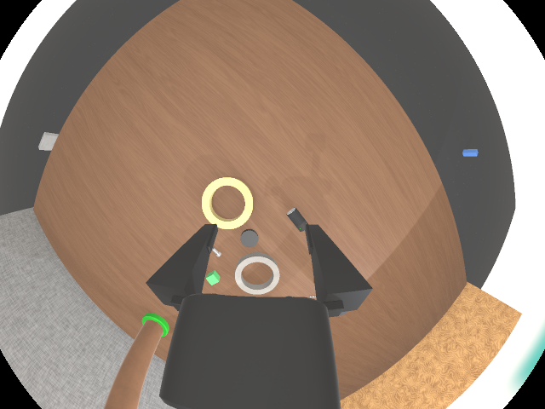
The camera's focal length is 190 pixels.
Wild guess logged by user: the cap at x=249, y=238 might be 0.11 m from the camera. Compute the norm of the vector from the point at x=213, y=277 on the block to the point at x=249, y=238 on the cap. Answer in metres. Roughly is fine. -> Taking depth into account, the point at x=213, y=277 on the block and the point at x=249, y=238 on the cap are 0.13 m apart.
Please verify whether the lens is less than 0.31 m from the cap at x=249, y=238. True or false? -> false
